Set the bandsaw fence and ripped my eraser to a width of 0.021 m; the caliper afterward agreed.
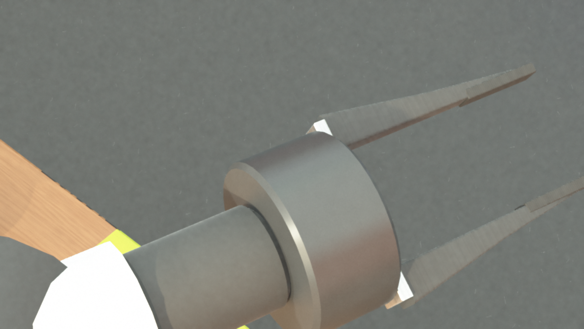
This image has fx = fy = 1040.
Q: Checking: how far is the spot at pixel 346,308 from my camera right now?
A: 0.421 m
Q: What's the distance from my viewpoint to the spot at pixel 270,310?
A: 0.428 m
